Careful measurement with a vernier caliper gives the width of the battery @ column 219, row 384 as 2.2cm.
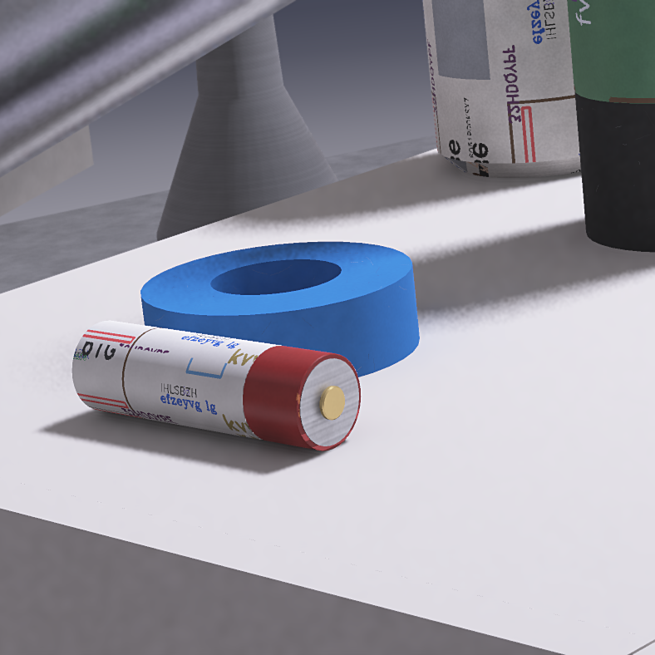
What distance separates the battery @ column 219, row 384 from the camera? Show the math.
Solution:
Physical span = 2.2 cm (as stated)
Edge pixels: (208, 430), (224, 337)
Apparent span = sqrt((224 - 208)^2 + (430 - 337)^2) = 94 px
Focal length ≈ 2600 px
Distance = focal length * physical span / apparent span = 2600 * 2.2 / 94 = 60.9 cm
